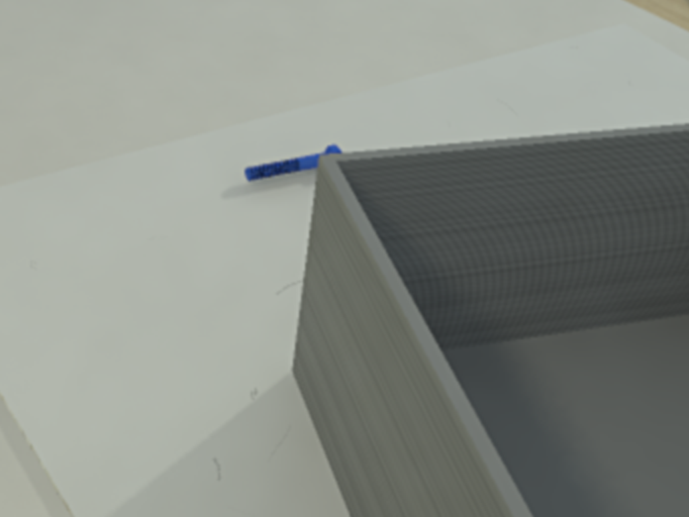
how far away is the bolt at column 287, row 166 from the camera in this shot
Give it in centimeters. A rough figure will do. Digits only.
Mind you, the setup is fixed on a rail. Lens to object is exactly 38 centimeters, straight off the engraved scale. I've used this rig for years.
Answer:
38
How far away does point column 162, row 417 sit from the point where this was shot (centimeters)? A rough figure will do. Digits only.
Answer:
29
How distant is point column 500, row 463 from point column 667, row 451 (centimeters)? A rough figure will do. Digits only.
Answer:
12
